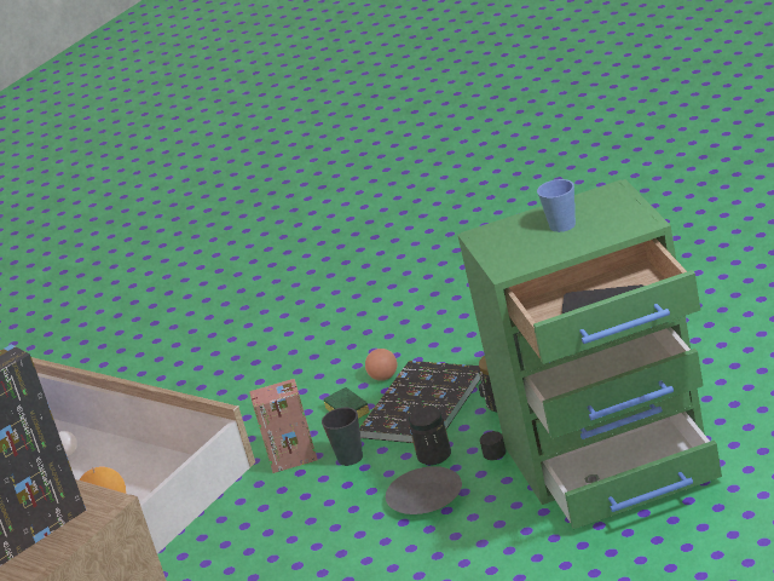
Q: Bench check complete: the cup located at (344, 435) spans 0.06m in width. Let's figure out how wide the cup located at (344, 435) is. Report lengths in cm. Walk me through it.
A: Physical size: about 6.0 cm, as given
So the width is 6.0 cm.
